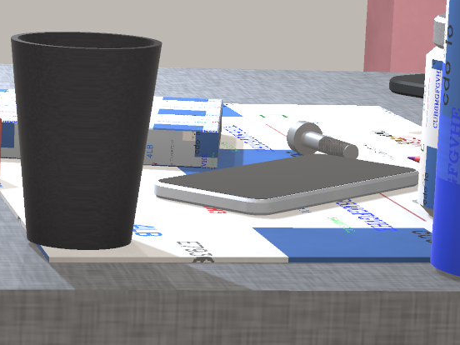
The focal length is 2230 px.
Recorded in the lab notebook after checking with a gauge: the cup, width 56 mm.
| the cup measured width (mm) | 56 |
